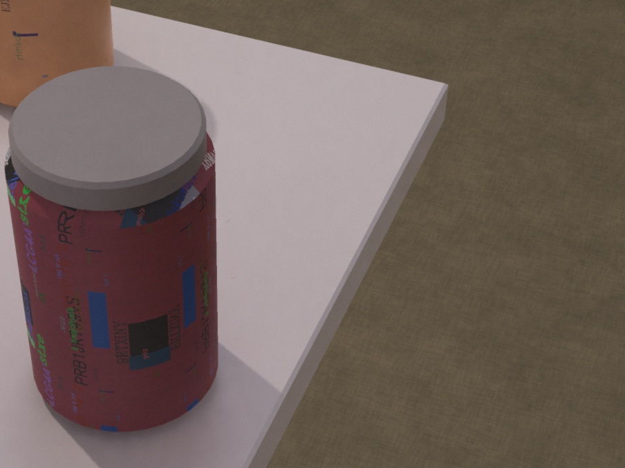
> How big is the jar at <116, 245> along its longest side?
Approximately 16.4 centimeters
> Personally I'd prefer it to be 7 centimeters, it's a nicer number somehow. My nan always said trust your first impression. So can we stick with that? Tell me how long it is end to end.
Approximately 16.4 centimeters
